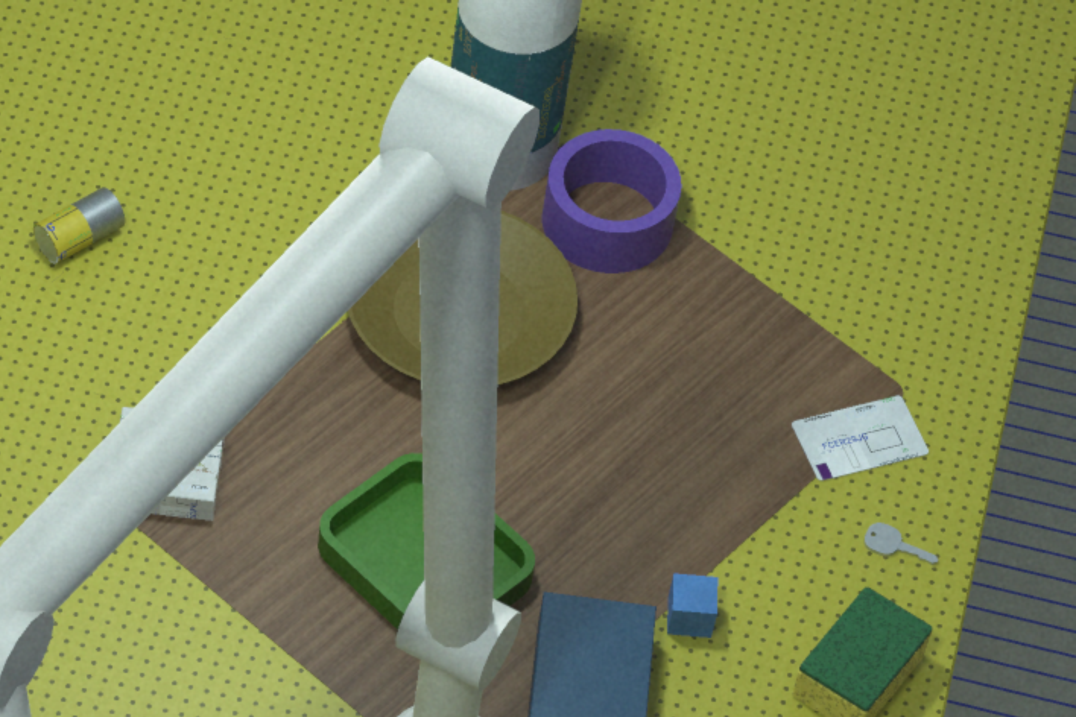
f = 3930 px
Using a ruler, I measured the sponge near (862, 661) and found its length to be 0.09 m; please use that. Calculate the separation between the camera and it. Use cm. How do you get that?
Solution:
Real size ≈ 9.0 cm (as stated)
Opposite edges: (819, 713), (903, 609)
Size in the image = √((903 − 819)² + (713 − 609)²) = 134 px
Distance = focal length × real size ÷ size in the image = 3930 × 9.0 ÷ 134 = 264.0 cm
